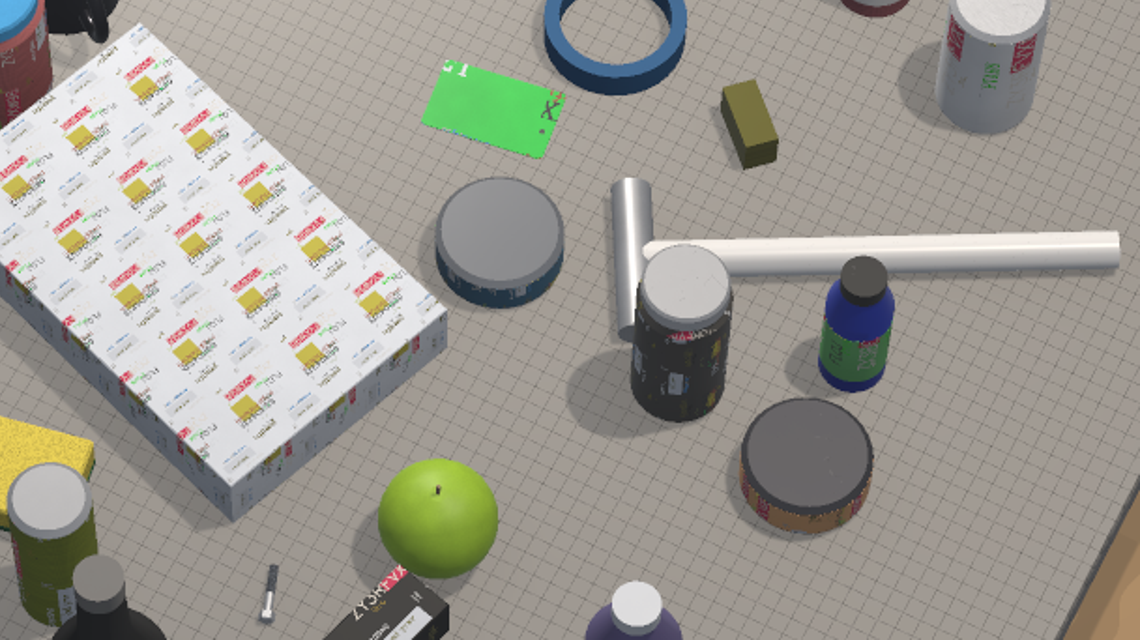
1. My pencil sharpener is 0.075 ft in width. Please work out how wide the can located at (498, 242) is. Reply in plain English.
In reality, the can located at (498, 242) is 0.3 ft wide.
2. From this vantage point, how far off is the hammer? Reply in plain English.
The hammer has a depth from the camera of 11.6 ft.
